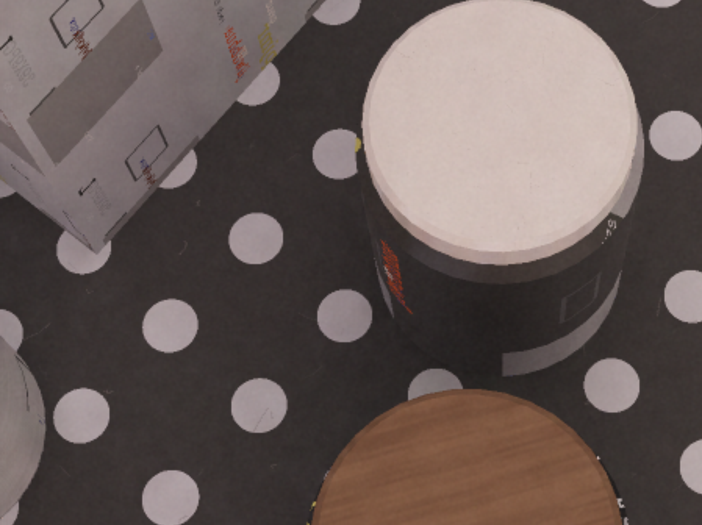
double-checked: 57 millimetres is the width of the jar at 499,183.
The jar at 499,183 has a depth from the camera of 357 millimetres.
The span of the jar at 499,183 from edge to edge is 57 millimetres.
